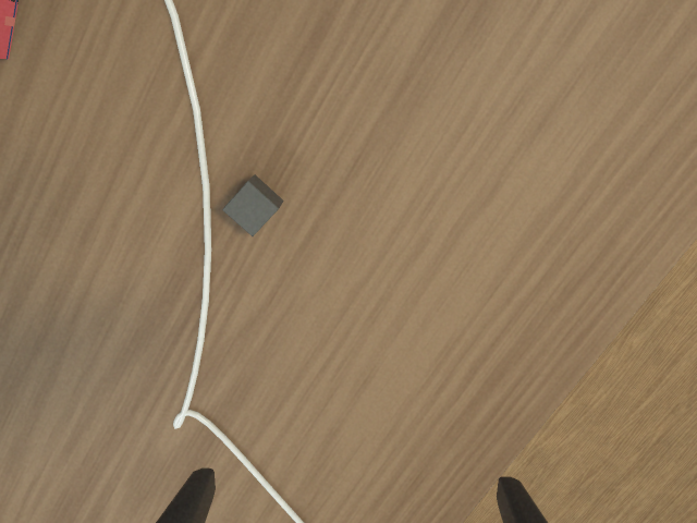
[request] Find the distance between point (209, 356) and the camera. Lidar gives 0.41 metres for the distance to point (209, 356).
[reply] The depth is 0.41 metres.
